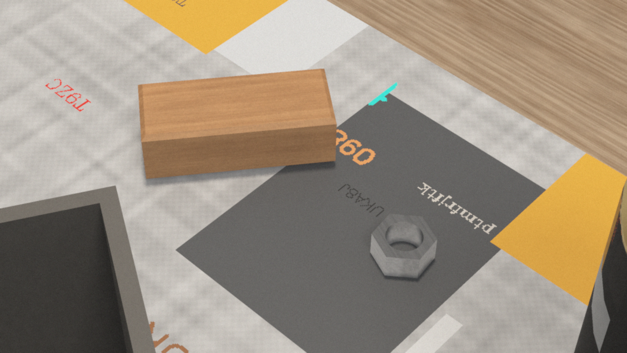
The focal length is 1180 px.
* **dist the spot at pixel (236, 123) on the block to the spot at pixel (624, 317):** 17 cm.
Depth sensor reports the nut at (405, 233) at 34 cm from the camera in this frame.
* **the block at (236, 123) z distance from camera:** 35 cm.
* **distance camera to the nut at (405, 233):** 34 cm.
